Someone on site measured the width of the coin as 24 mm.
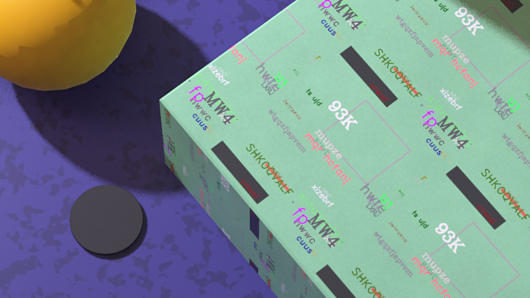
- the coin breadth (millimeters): 24
